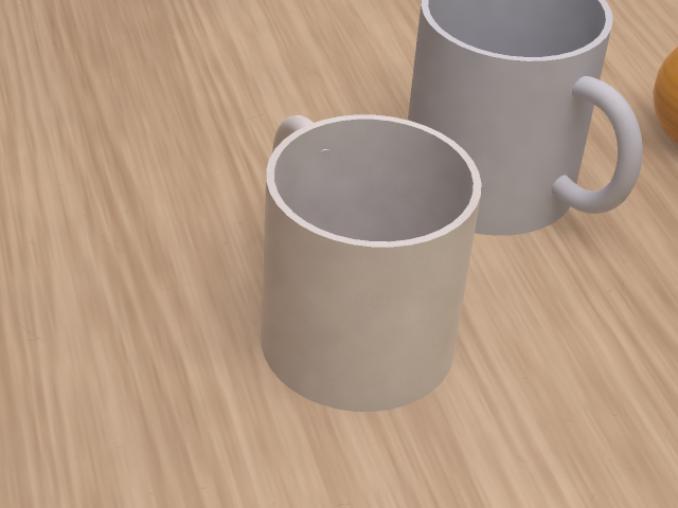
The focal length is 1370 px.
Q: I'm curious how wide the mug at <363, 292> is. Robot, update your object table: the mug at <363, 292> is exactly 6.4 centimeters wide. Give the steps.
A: Physical size ~ 6.4 cm (your figure)
So the width is 6.4 cm.
